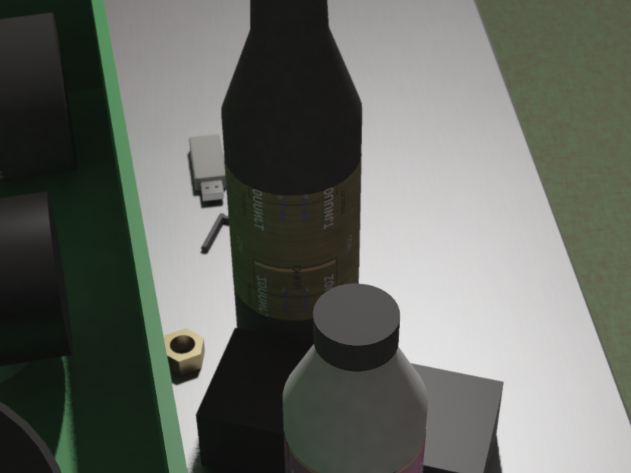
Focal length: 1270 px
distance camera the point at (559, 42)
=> 78.7 inches
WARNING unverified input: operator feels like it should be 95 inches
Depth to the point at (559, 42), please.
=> 78.7 inches
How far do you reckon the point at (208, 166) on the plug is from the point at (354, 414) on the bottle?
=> 11.8 inches
